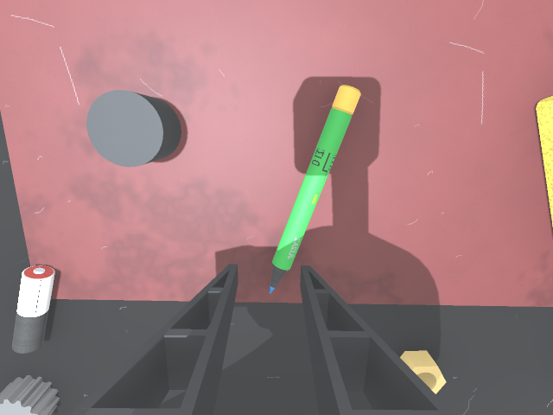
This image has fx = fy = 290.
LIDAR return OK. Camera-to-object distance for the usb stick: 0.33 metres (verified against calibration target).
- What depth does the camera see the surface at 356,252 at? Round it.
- 0.18 metres.
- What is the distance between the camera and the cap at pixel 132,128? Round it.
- 0.12 metres.
